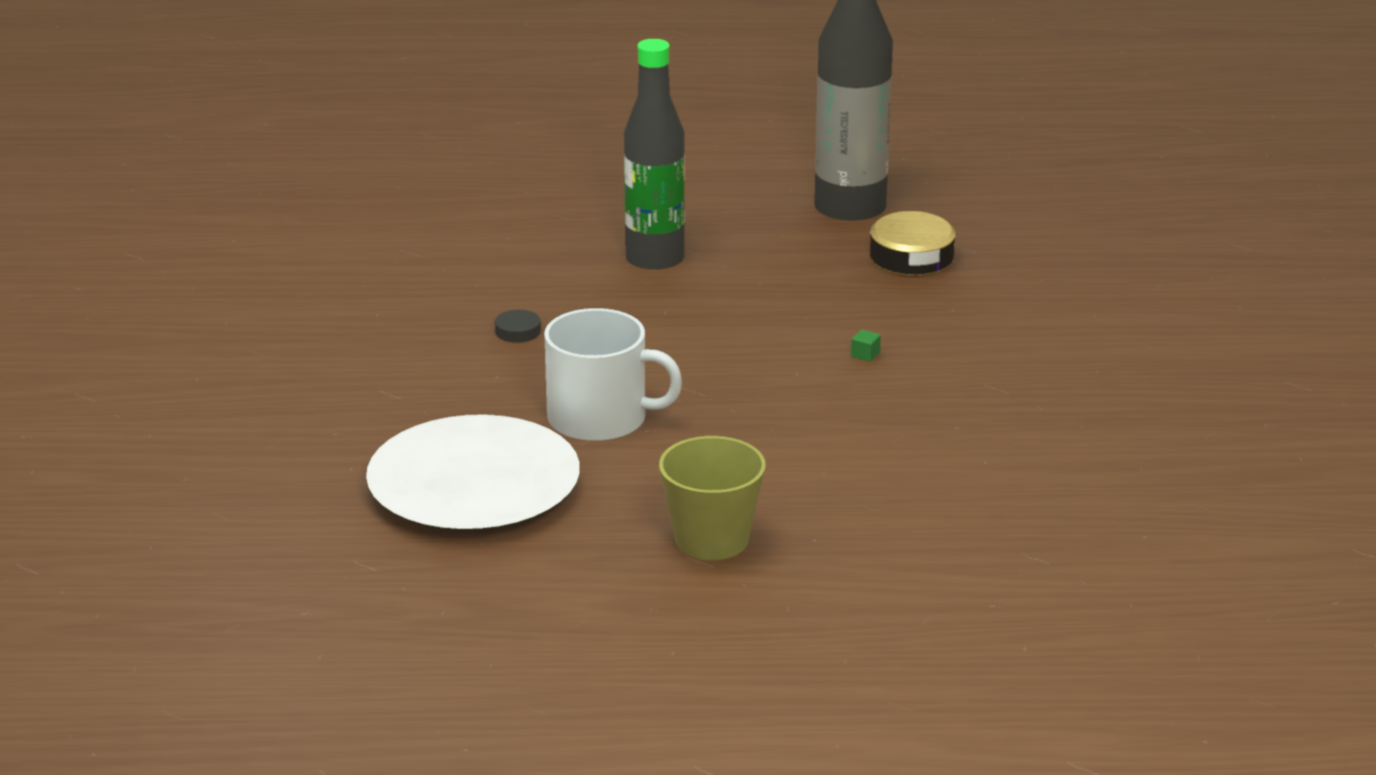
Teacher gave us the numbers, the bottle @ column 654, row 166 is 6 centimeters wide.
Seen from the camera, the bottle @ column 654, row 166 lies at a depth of 277 centimeters.
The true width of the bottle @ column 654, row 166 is 6 centimeters.
